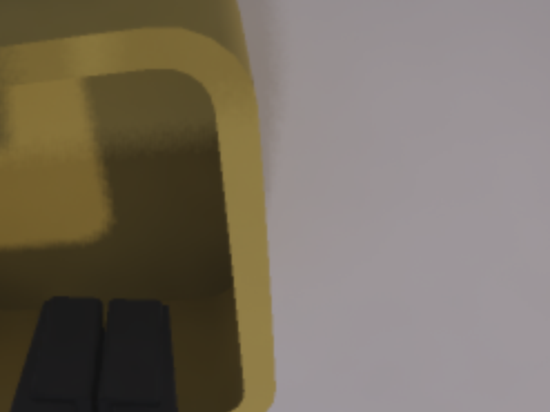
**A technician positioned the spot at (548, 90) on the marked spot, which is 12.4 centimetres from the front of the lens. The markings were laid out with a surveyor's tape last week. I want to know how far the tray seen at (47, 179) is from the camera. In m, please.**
In camera coordinates, the tray seen at (47, 179) has a depth of 0.121m.

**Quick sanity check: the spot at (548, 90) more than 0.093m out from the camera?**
yes

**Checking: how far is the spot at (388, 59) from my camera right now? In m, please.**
The spot at (388, 59) has a depth from the camera of 0.117m.

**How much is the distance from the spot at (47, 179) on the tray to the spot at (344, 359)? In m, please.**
Measured in 3D, the distance from the spot at (47, 179) on the tray to the spot at (344, 359) is 0.078m.

